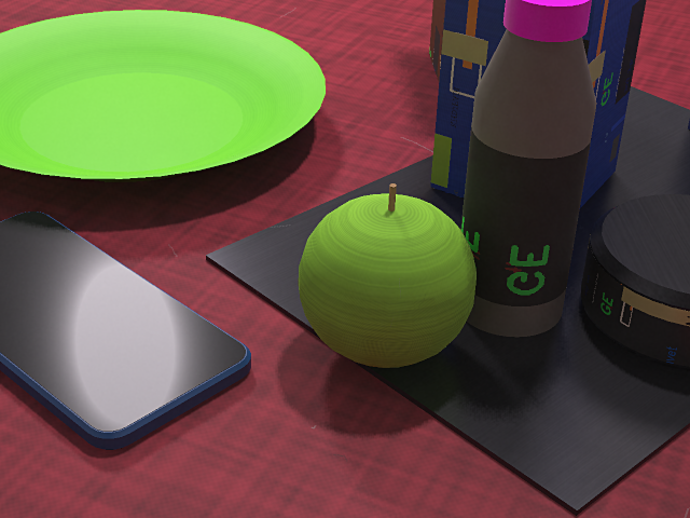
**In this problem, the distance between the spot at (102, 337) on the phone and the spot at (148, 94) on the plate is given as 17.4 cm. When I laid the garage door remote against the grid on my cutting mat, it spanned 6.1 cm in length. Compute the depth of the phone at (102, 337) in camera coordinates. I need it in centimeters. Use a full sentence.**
Along the camera's viewing axis, the phone at (102, 337) is 34.5 cm out.

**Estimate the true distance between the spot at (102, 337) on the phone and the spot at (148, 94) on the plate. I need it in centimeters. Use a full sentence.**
A straight line from the spot at (102, 337) on the phone to the spot at (148, 94) on the plate would be 17.4 cm long.

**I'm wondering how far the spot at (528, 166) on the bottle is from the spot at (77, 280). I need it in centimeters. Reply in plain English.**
Straight-line distance, the spot at (528, 166) on the bottle to the spot at (77, 280): 14.7 cm.

